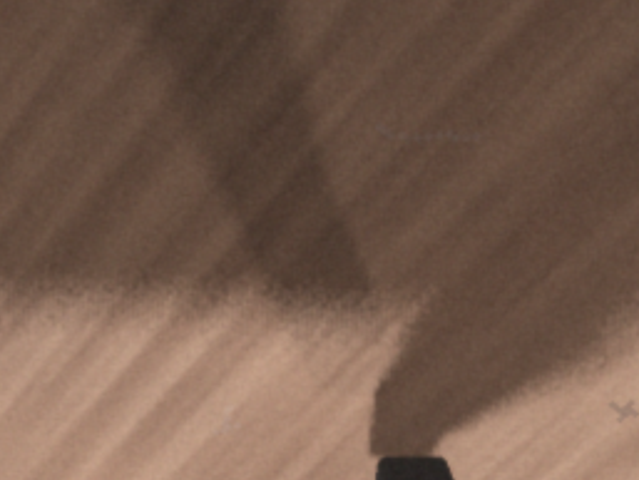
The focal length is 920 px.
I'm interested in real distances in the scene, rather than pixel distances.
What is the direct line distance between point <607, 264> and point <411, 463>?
approx. 0.03 m

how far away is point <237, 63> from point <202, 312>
approx. 0.028 m

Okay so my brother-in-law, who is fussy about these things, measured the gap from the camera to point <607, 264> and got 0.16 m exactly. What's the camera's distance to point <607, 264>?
0.16 m

